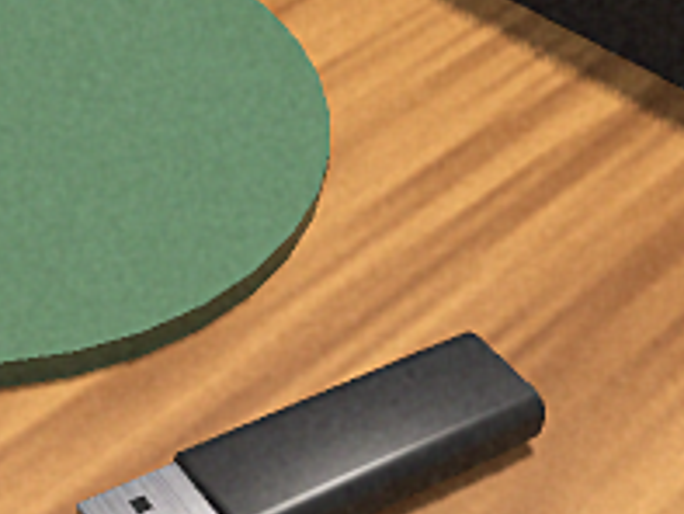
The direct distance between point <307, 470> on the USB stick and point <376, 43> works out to 0.091 m.
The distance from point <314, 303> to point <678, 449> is 0.044 m.
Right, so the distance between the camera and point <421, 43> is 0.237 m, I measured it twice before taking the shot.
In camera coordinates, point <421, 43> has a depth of 0.237 m.
